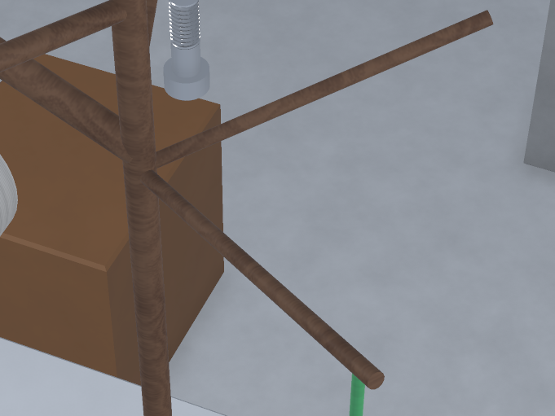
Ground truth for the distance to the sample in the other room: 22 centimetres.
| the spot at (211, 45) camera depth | 239.8 centimetres |
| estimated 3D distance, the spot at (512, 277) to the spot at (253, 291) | 34.1 centimetres |
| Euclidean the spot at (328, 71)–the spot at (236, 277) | 44.1 centimetres |
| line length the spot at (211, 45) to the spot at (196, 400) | 68.4 centimetres |
